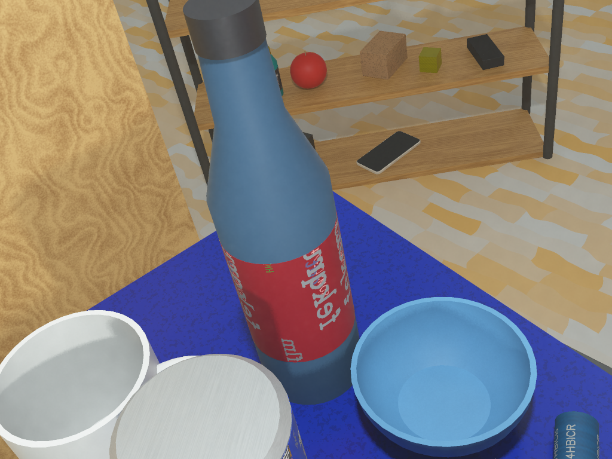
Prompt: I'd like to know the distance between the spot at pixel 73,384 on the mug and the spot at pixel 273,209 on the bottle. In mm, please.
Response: About 169 mm apart.

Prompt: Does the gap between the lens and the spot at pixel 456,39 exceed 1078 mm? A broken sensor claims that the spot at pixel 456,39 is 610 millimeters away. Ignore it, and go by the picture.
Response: yes

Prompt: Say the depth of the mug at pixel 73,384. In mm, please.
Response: Around 398 mm.

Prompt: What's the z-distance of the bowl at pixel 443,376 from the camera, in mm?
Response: I'd estimate 406 mm.

